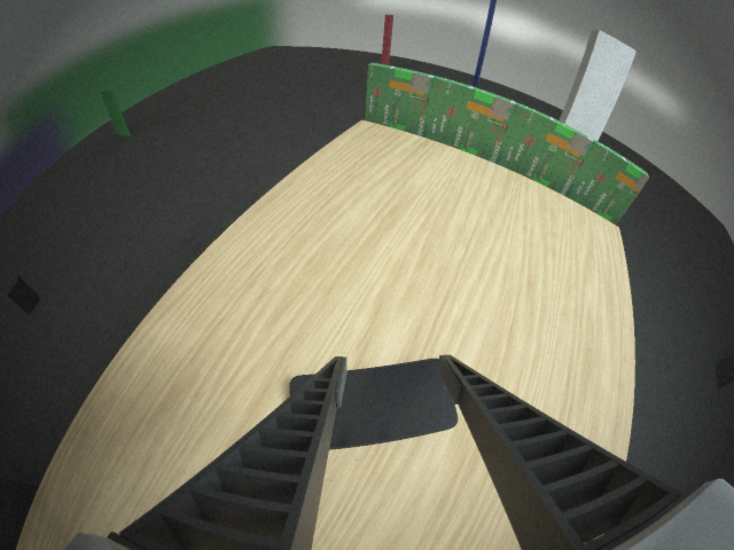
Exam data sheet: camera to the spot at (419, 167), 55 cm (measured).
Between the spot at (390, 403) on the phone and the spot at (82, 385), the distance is 168.7 cm.
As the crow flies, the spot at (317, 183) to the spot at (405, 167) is 17.7 cm.
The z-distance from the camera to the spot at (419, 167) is 55 cm.
